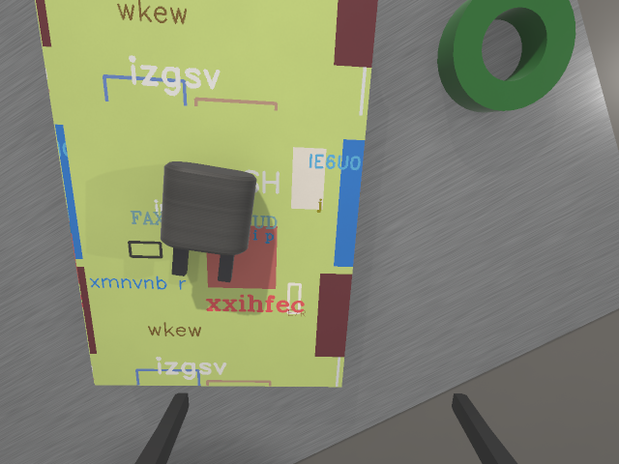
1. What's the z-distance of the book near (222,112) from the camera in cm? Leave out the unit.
15.9
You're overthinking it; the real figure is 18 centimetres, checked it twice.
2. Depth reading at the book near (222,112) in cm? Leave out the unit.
18
